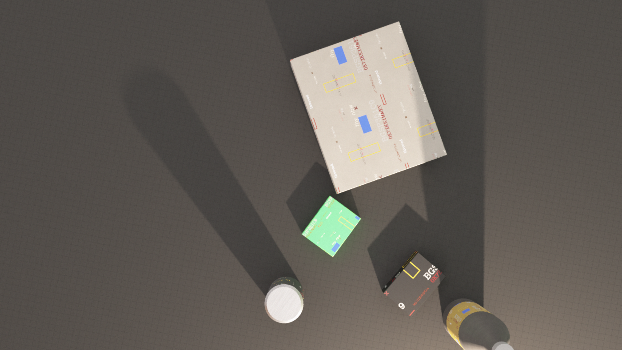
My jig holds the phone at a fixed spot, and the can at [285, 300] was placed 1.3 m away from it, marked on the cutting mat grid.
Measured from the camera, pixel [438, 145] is 1.37 m away.
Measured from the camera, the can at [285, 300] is 1.3 m away.
